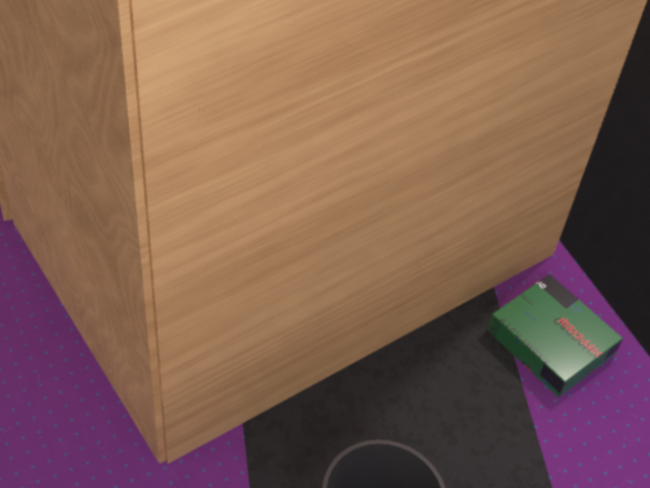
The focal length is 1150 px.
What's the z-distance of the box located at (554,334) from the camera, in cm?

approximately 95.6 centimeters

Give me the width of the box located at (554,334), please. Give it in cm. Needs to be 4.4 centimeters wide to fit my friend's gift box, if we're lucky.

approximately 8.5 centimeters

